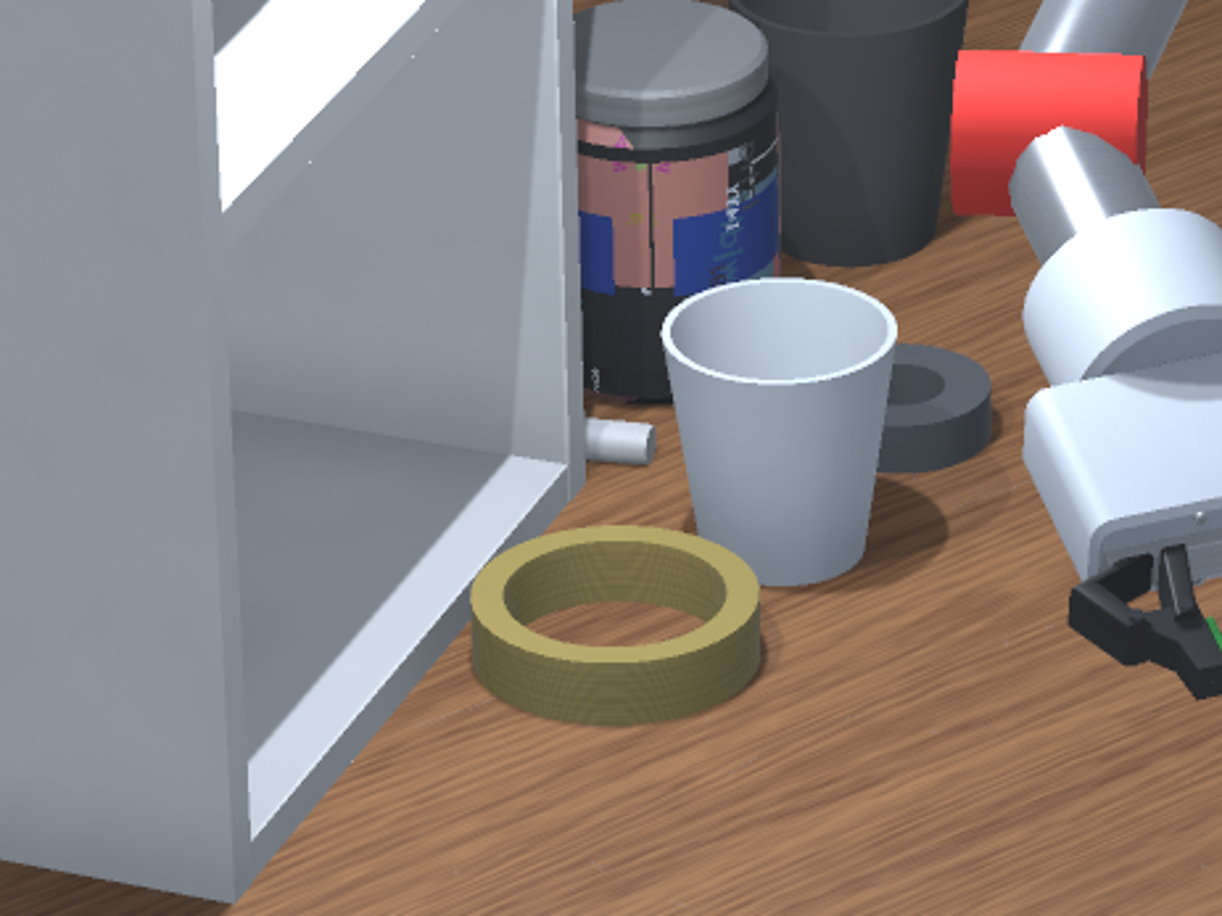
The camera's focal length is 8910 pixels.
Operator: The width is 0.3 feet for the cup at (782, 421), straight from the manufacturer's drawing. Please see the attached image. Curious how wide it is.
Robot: 0.3 feet
